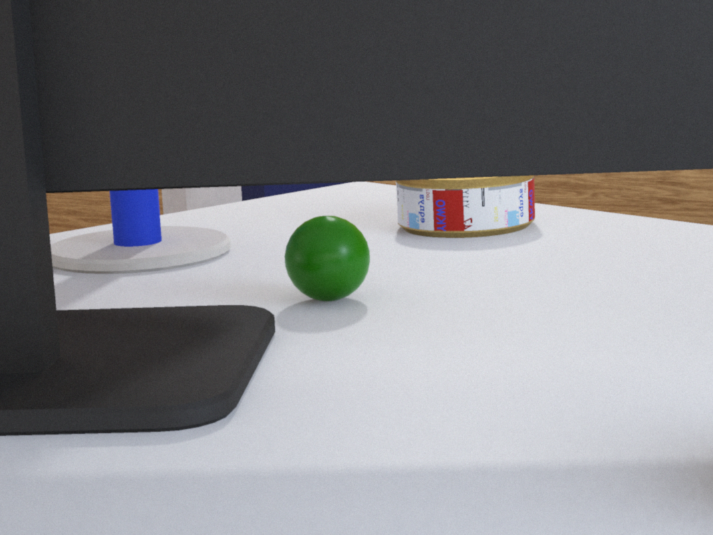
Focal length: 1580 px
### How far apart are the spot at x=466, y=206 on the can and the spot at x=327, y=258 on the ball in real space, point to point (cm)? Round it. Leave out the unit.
19

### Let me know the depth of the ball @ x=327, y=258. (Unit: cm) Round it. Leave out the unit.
77

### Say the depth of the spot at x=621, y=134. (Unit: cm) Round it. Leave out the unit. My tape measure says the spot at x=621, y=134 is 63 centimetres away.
63

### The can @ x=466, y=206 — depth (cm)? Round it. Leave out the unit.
93

